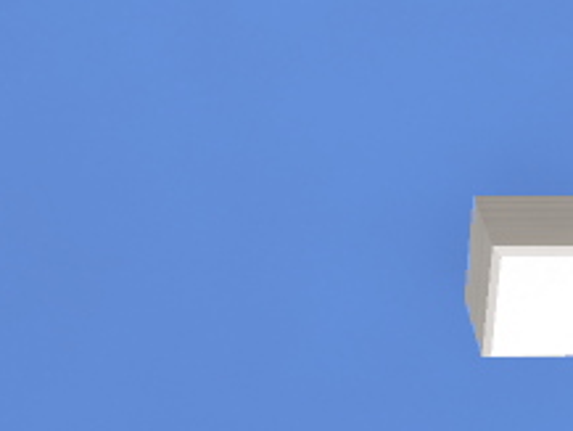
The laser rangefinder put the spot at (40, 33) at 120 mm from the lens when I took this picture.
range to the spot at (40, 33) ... 120 mm
